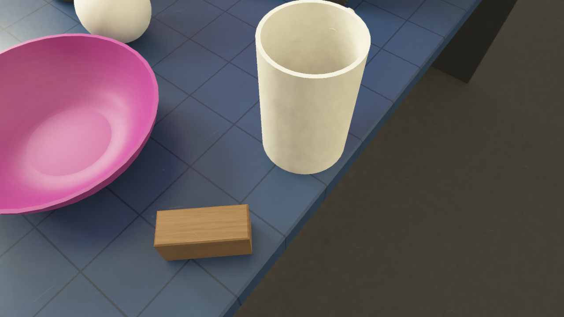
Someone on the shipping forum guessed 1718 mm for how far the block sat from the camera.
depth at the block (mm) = 250
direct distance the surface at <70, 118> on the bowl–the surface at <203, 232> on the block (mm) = 176
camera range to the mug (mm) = 233
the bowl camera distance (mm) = 333
